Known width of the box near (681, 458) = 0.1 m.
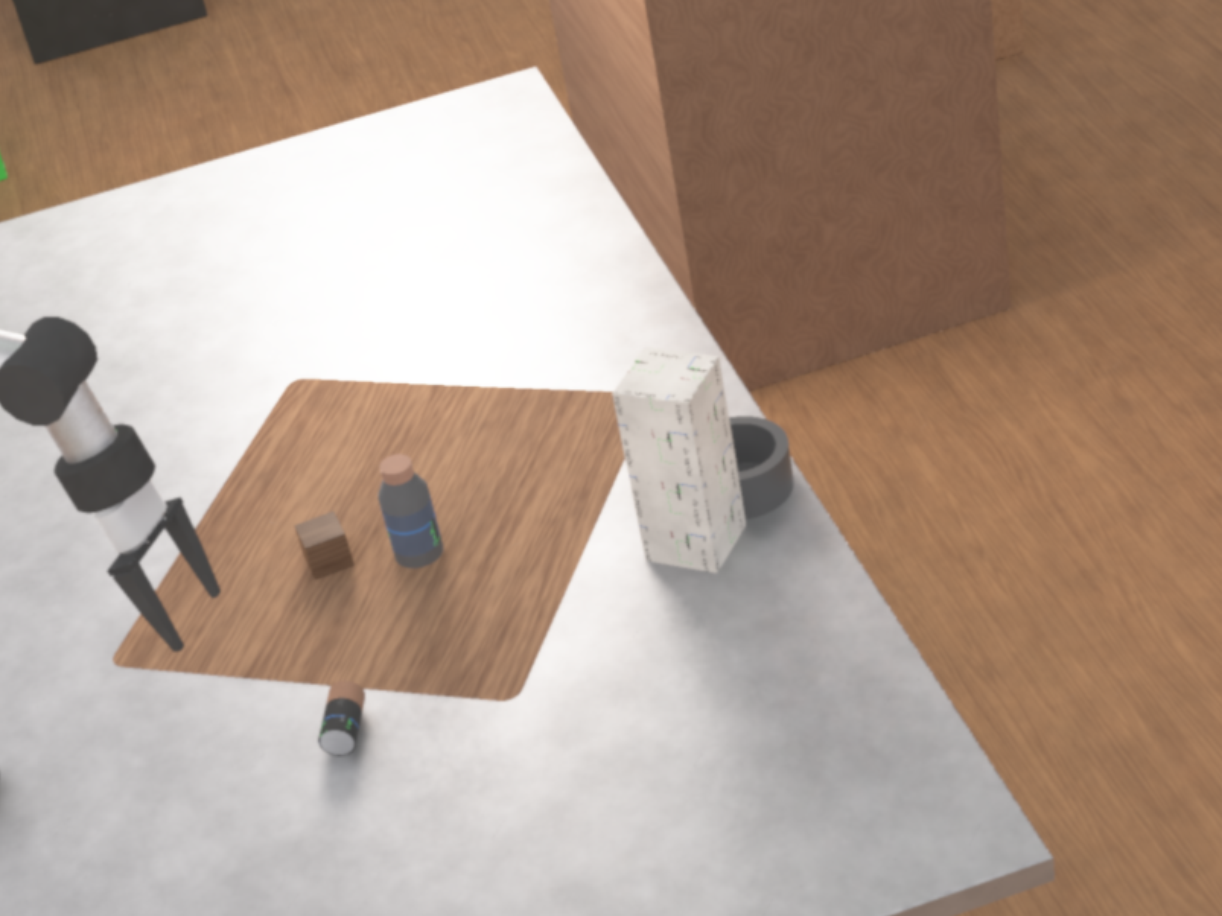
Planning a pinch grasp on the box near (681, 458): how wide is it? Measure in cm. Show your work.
Actual span = 10.0 cm (as stated)
Answer: 10.0 cm
